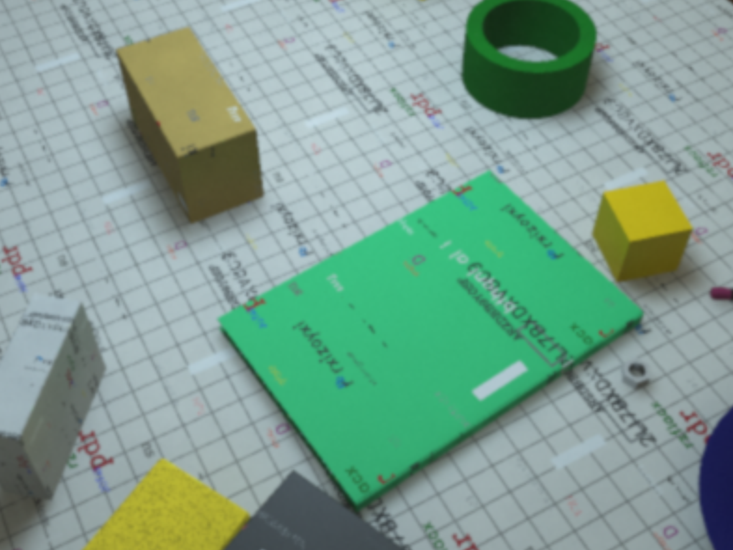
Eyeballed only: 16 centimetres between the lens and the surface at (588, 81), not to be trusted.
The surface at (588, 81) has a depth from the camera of 80.4 centimetres.
